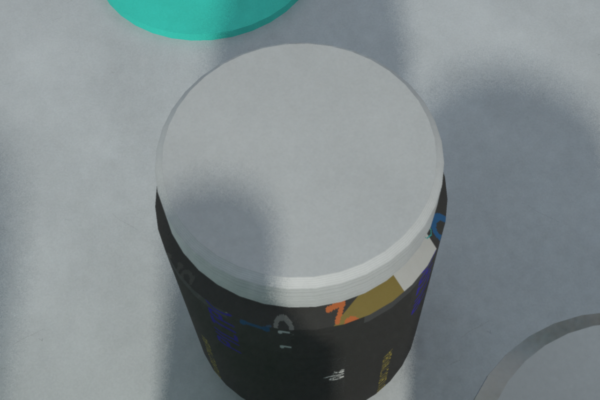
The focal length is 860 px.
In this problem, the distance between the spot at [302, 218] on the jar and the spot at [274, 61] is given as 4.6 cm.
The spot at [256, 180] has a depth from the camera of 20.2 cm.
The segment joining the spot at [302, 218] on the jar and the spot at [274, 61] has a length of 4.6 cm.
